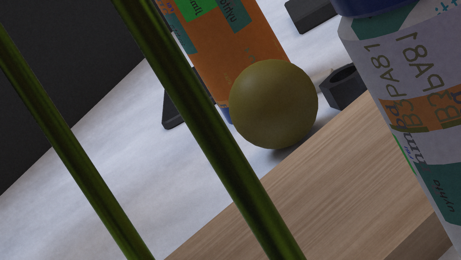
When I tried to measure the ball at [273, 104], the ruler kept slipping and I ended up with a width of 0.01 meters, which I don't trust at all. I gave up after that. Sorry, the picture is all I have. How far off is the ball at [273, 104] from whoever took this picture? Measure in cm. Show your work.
Real span: about 5.6 cm
Opposite edges: (241, 72), (305, 135)
Span in pixels = sqrt((305 - 241)^2 + (135 - 72)^2) = 90 px
Focal length: about 1000 px
Distance from the camera = focal length * real span / span in pixels = 1000 * 5.6 / 90 = 62.2 cm
